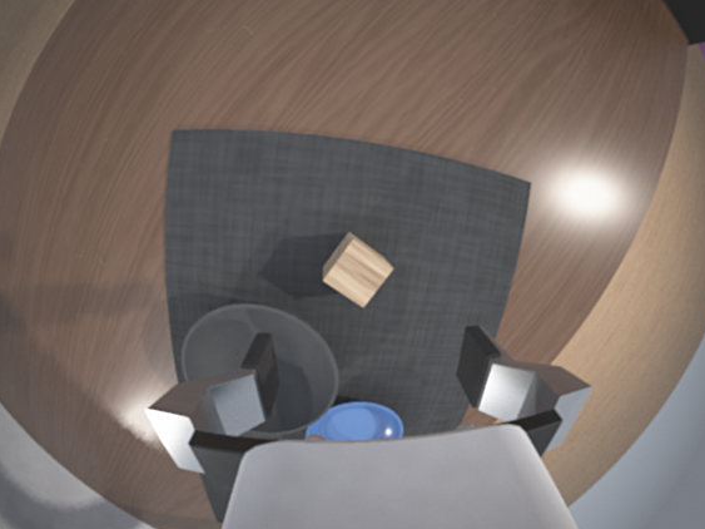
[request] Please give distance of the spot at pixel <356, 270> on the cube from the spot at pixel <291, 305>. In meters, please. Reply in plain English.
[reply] ~0.08 m
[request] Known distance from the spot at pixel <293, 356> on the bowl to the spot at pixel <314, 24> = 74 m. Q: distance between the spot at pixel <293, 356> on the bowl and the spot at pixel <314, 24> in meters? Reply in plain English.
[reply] I think there's been a mix-up: it looks like 0.3 m, not 74 m.
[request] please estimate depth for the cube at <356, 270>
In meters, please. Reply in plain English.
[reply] 0.21 m or so.
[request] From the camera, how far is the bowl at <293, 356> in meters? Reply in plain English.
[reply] Close to 0.26 m.
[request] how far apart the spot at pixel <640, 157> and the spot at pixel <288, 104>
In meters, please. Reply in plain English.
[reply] Around 0.46 m, point to point.
